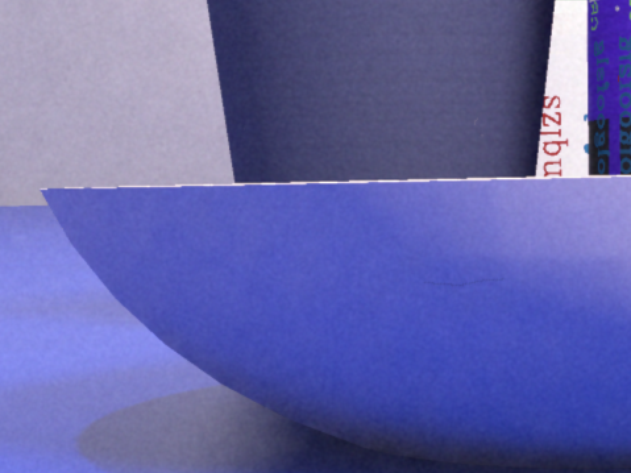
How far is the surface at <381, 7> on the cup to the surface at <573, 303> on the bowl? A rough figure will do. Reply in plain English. The distance from the surface at <381, 7> on the cup to the surface at <573, 303> on the bowl is 19 cm.
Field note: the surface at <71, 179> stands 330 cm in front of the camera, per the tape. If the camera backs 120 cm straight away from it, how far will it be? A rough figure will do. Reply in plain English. That comes to 450 cm.
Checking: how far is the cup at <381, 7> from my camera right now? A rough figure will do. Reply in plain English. Along the camera's viewing axis, the cup at <381, 7> is 35 cm out.
